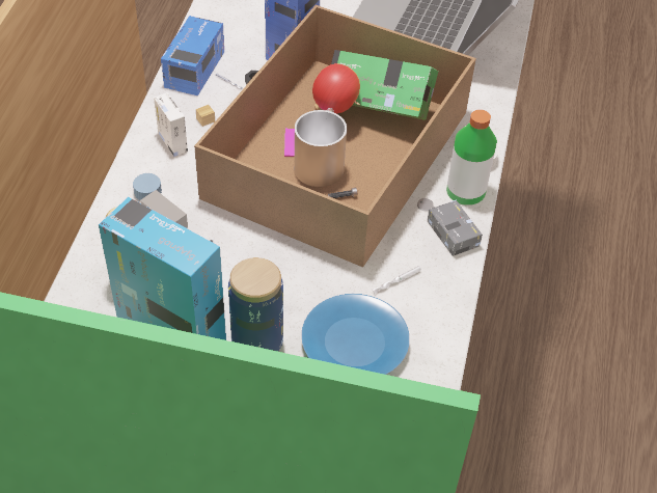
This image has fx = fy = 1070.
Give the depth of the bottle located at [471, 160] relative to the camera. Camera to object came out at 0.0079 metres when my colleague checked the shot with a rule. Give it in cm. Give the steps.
0.0079 metres can't be right, so I'll go by the picture.
Physical span ≈ 6.1 cm
Opposite edges: (453, 153), (492, 161)
Span in pixels = √((492 − 453)² + (161 − 153)²) = 40 px
Distance = focal length × physical span ÷ span in pixels = 1070 × 6.1 ÷ 40 = 163.2 cm
